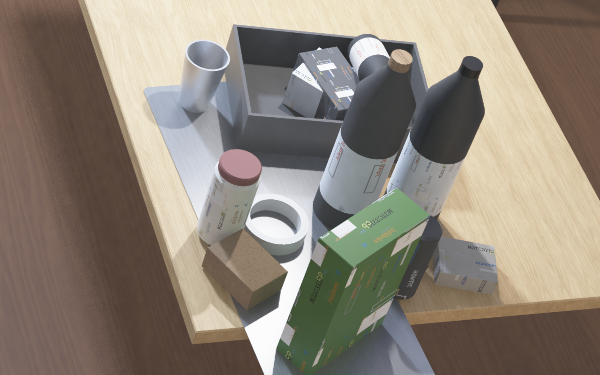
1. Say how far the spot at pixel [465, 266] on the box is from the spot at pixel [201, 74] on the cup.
About 1.6 ft.
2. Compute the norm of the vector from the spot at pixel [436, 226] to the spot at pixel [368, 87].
About 0.7 ft.
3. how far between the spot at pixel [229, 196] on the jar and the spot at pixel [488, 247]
About 1.4 ft.
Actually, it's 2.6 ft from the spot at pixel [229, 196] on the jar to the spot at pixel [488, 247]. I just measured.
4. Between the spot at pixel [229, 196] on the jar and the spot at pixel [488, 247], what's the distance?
2.6 ft.
